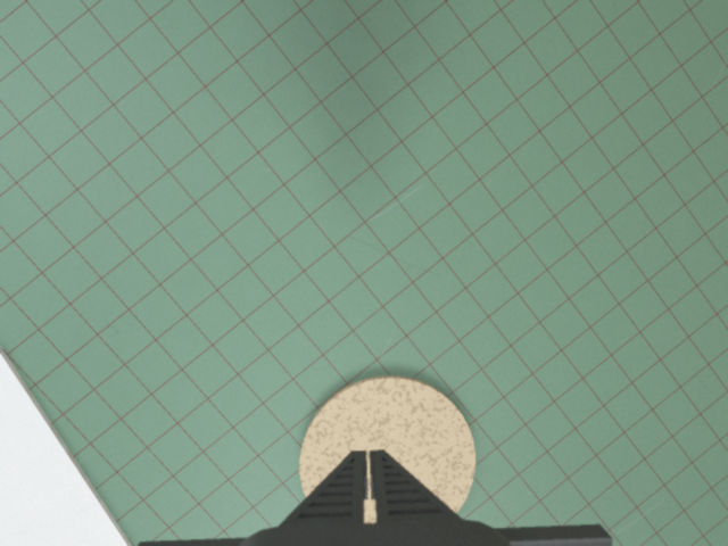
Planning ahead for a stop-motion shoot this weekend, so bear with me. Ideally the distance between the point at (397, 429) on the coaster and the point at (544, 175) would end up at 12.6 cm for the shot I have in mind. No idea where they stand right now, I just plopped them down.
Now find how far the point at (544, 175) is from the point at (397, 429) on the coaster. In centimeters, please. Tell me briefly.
Estimated: 14.8 cm.
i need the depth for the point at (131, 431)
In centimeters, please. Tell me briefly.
Depth: 22.2 cm.
